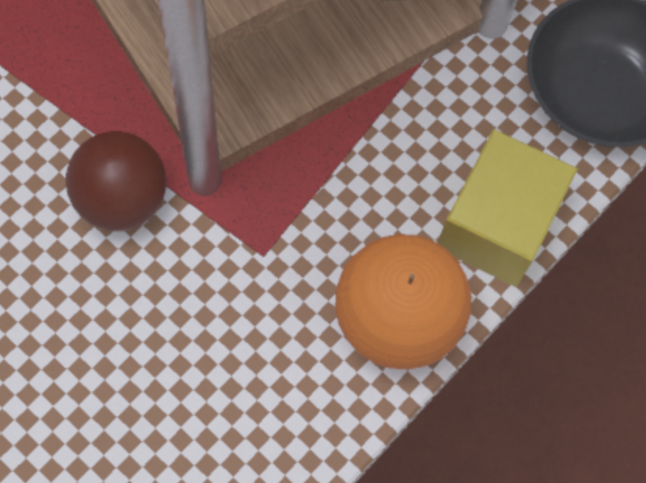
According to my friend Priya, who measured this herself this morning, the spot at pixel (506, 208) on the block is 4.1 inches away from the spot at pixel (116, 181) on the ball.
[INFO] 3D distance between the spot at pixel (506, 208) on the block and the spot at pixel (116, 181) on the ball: 4.1 inches
